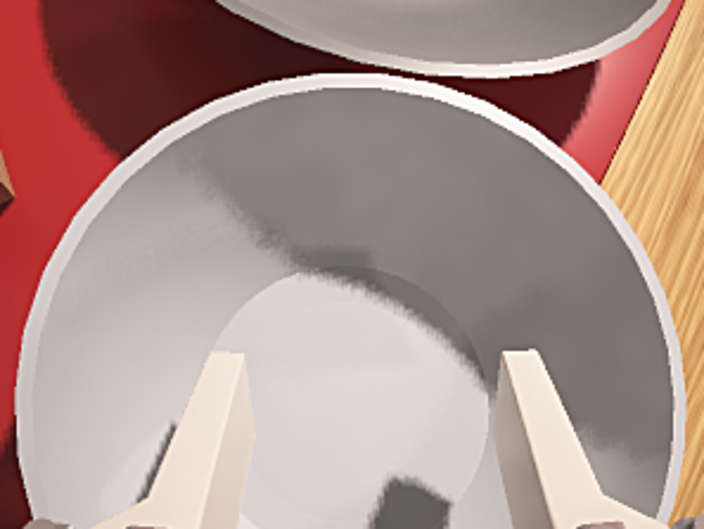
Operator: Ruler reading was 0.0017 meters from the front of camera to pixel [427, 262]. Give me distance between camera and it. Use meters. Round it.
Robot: About 0.15 meters, going by the photo. Is 0.0017 meters a typo?
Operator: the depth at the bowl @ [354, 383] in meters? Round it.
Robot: About 0.14 meters
